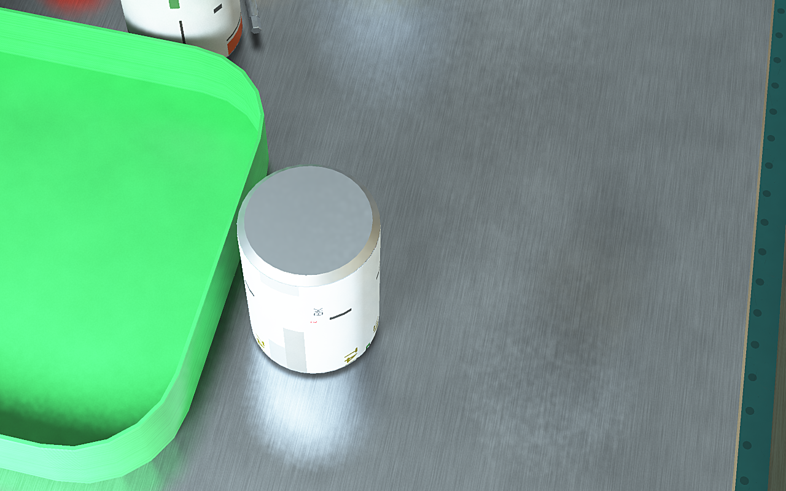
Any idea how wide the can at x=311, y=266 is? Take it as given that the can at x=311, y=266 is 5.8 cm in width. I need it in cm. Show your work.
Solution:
Physical size = 5.8 cm (your figure)
So the width is 5.8 cm.
